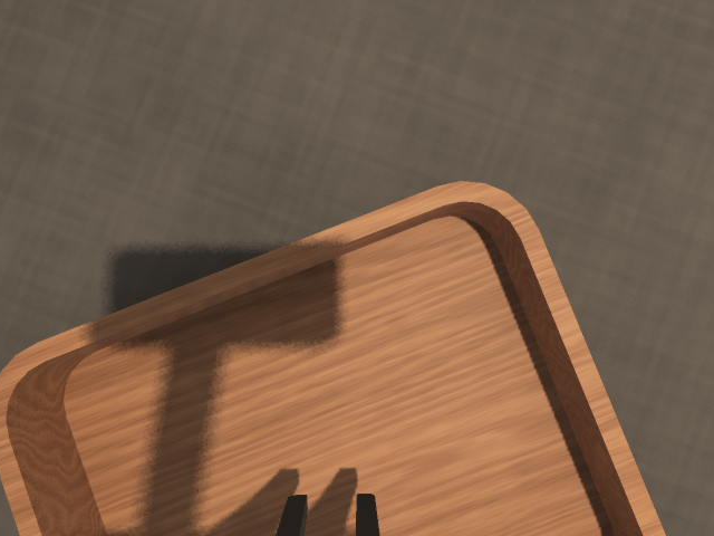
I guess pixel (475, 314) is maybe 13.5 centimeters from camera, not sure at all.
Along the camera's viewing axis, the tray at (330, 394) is 17.3 centimeters out.
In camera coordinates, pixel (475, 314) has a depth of 17.3 centimeters.
